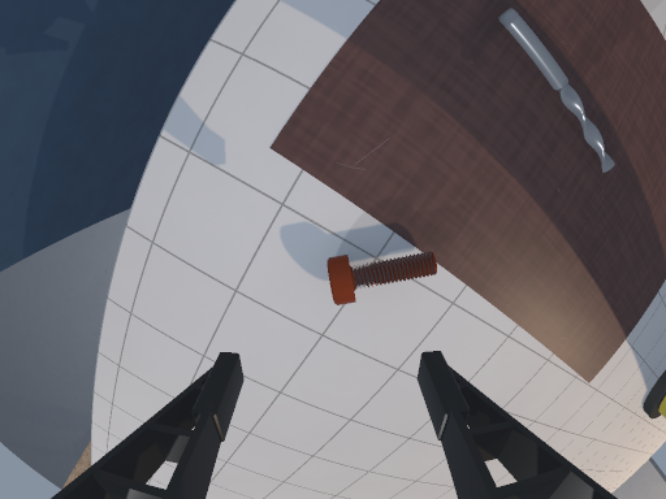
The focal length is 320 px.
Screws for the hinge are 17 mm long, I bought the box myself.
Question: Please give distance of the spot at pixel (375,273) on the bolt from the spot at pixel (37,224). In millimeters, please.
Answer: 639 mm

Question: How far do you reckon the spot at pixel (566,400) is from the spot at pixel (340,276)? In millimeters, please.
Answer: 248 mm

